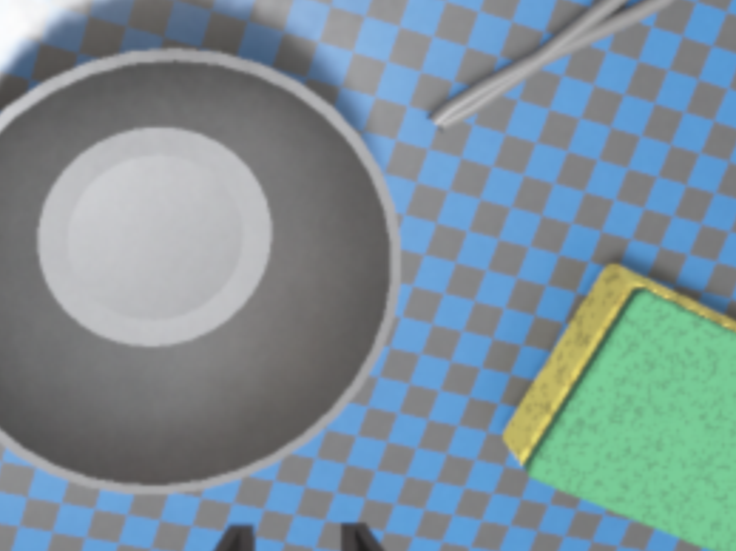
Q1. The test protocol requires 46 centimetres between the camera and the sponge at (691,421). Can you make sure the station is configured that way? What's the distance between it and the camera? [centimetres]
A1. 41.7 centimetres

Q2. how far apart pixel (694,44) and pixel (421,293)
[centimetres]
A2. 11.3 centimetres

